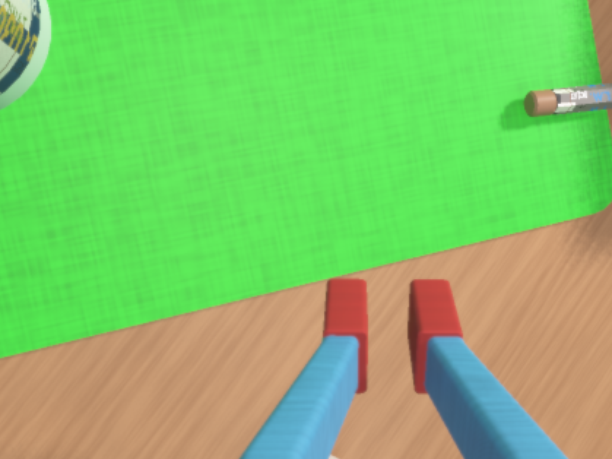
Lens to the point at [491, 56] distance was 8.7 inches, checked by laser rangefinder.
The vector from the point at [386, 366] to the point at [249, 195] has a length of 3 inches.
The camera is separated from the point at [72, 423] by 8.2 inches.
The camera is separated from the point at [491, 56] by 8.7 inches.
